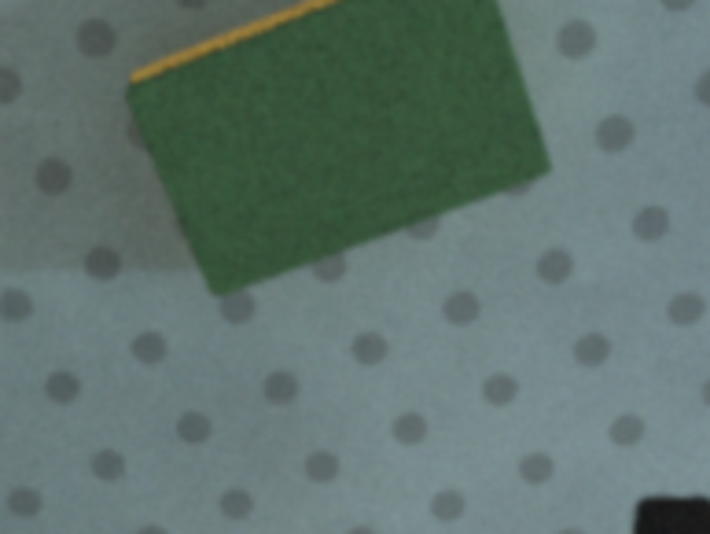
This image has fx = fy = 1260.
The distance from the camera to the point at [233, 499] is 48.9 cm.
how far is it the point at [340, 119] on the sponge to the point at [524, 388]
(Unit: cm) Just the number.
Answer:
13.6
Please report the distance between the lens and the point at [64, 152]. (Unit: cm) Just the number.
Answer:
43.6
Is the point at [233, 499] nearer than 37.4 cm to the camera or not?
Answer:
No
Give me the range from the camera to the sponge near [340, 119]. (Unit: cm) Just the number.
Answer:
41.3
